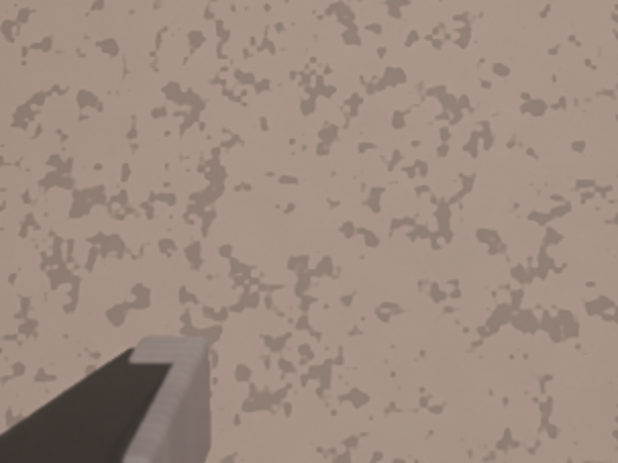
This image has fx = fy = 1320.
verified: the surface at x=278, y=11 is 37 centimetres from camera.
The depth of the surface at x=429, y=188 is 35 centimetres.
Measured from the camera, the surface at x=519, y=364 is 34 centimetres away.
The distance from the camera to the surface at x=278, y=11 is 37 centimetres.
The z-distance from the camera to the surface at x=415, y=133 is 36 centimetres.
